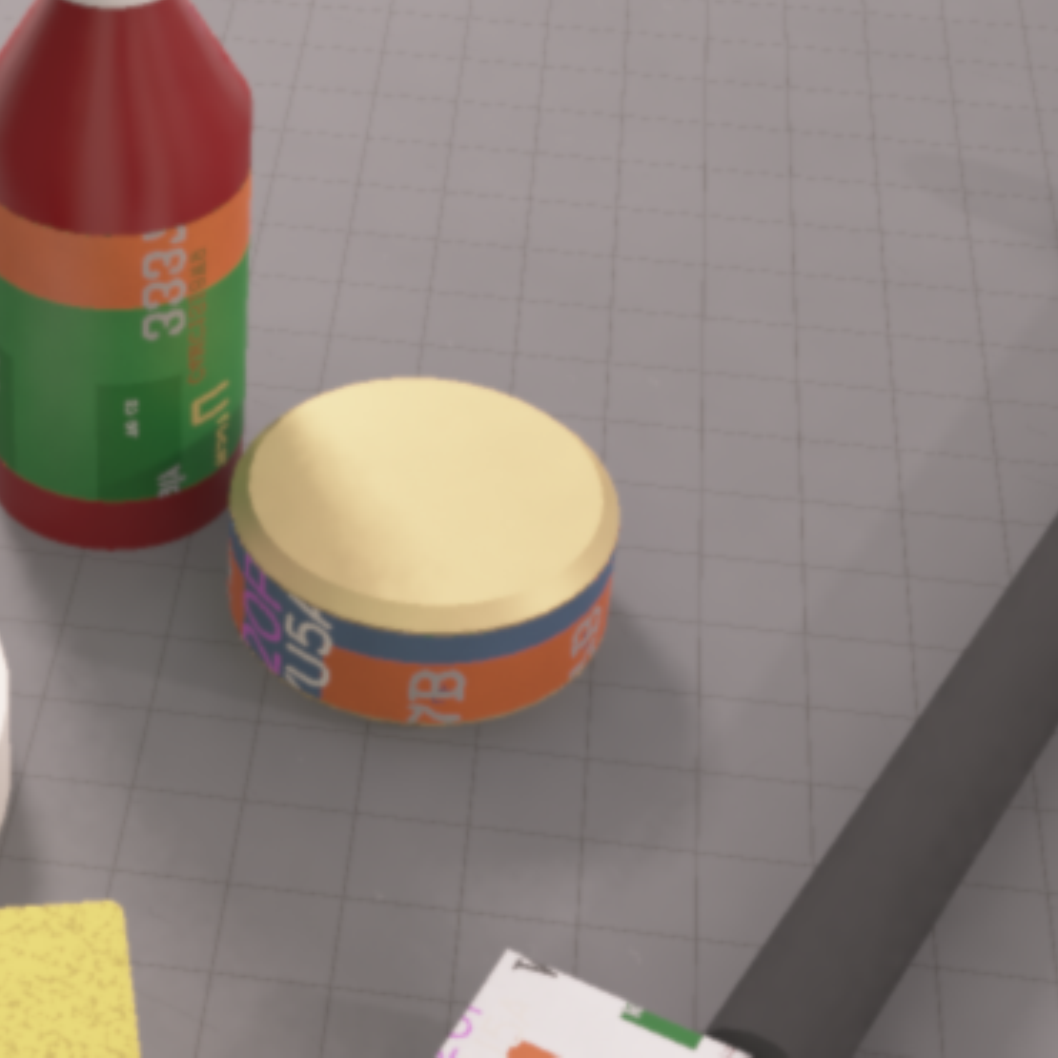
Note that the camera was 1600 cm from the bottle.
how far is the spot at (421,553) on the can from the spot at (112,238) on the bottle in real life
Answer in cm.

about 9 cm

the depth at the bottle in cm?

Roughly 60 cm. The 1600 cm figure must have the wrong number or unit.

